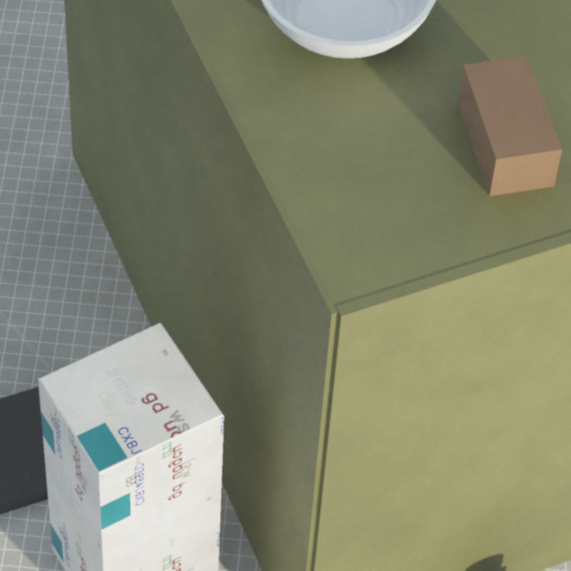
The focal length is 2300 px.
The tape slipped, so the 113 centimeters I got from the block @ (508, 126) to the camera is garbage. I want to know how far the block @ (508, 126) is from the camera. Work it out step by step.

True size ≈ 6.7 cm
Edge pixels: (488, 62), (531, 189)
Size in pixels = √((531 - 488)² + (189 - 62)²) = 134 px
Depth = focal length · true size / size in pixels = 2300 · 6.7 / 134 = 115.0 cm
